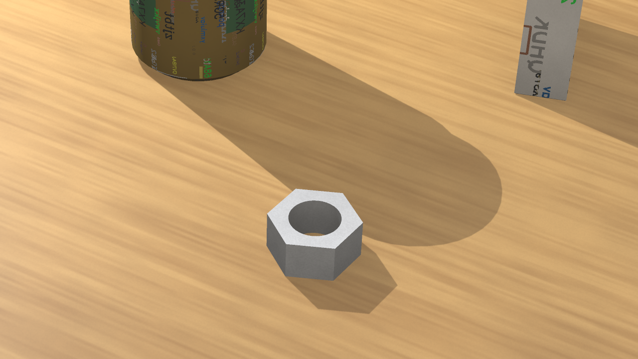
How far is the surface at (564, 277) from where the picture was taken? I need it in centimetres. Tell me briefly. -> Approximately 74.9 centimeters.
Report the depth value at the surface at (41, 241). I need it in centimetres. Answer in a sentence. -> It's roughly 75.6 centimeters from the lens.
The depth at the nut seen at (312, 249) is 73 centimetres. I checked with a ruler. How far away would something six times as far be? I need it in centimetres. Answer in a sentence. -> That comes to 438 centimeters.
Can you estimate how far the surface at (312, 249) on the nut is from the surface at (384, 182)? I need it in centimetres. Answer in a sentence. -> I get 8 centimeters.
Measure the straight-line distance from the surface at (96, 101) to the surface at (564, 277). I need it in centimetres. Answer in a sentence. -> It comes to 26 centimeters.
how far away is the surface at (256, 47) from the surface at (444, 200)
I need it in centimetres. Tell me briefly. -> 14 centimeters
